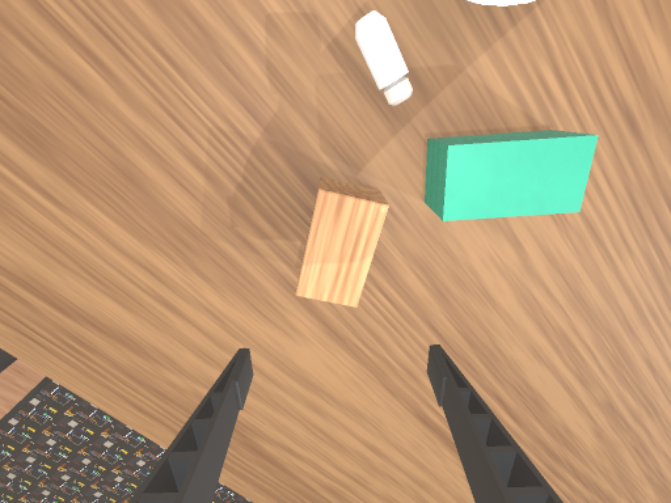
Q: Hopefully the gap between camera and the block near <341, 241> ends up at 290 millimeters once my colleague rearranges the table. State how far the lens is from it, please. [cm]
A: roughly 23.4 cm
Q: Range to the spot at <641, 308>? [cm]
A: roughly 31.4 cm
